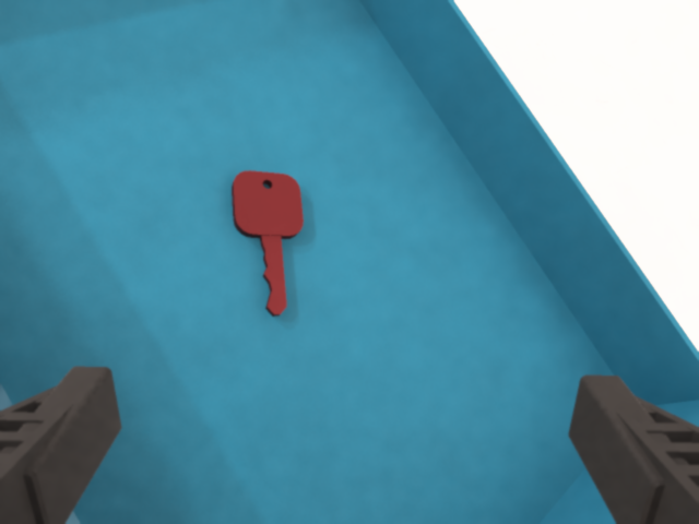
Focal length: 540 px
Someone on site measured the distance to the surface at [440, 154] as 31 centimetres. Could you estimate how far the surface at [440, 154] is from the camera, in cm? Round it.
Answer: 31
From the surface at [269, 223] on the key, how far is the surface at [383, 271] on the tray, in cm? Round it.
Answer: 6
